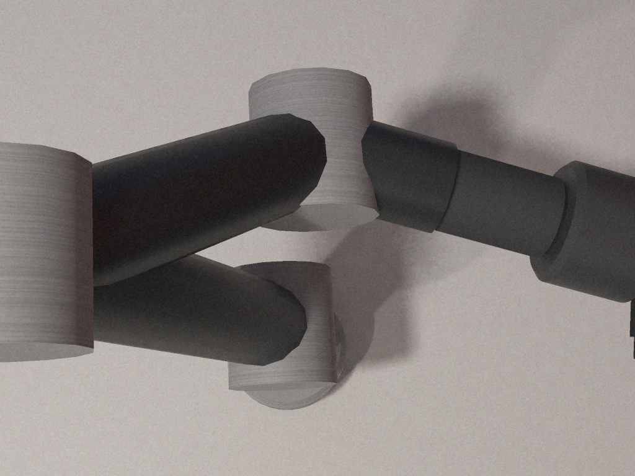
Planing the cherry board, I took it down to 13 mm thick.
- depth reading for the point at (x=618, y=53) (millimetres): 825
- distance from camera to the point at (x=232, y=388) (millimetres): 627
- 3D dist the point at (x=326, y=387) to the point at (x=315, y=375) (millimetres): 136
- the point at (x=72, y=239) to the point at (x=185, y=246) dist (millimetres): 75
